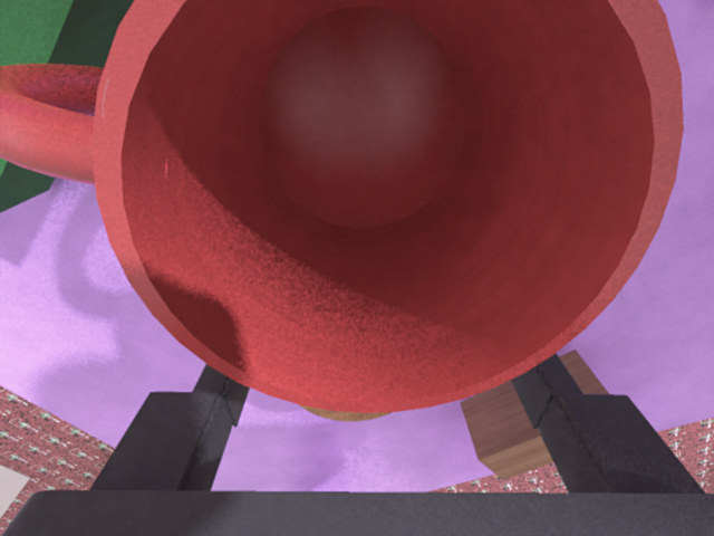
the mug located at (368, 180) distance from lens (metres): 0.117
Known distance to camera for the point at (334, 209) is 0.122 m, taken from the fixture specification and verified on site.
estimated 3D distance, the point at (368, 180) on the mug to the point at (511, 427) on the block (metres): 0.144
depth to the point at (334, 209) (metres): 0.122
